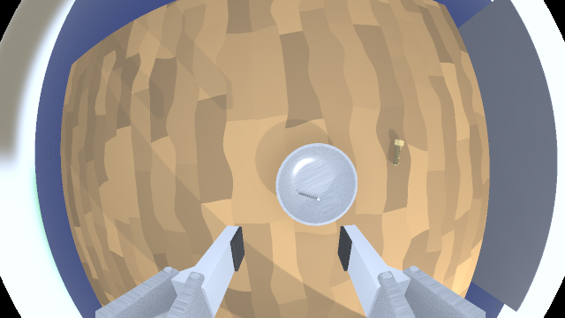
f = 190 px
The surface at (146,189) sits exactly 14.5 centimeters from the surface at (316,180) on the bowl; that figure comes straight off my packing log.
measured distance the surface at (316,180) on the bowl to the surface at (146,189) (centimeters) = 14.5
